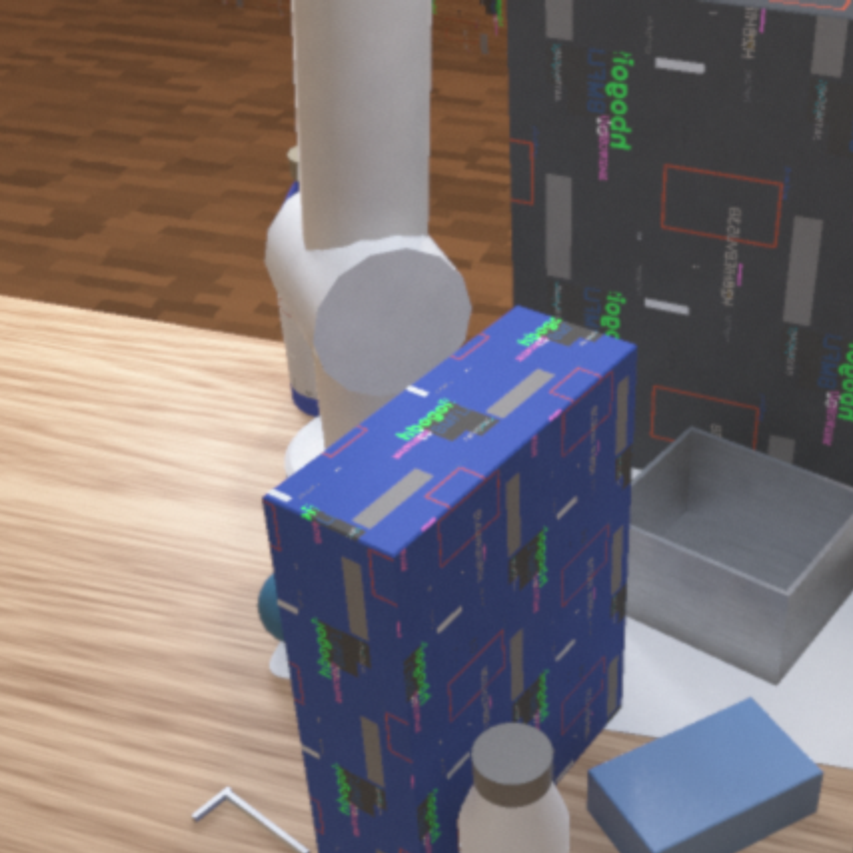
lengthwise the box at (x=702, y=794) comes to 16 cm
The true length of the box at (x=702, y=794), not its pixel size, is 16 cm.
